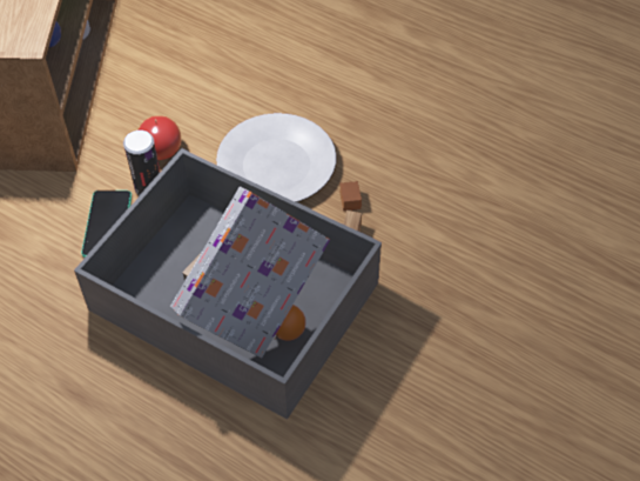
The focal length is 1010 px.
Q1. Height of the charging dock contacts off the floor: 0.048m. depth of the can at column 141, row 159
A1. The range from the camera to the can at column 141, row 159 is 1.77m.

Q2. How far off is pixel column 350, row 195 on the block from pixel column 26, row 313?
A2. Straight-line distance, pixel column 350, row 195 on the block to pixel column 26, row 313: 0.6m.

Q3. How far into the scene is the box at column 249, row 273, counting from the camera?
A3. The distance from the camera to the box at column 249, row 273 is 1.57m.

